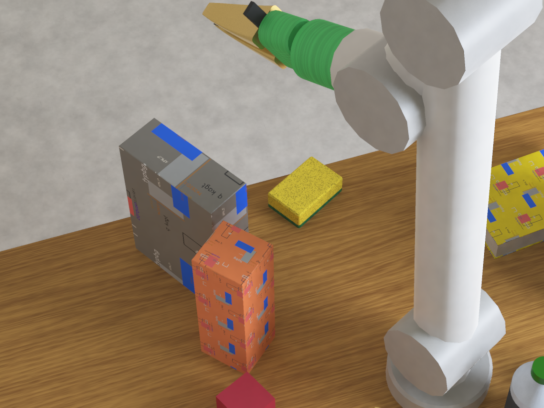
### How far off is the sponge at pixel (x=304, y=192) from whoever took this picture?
173.2 cm.

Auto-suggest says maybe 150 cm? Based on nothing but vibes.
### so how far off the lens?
173.2 cm.

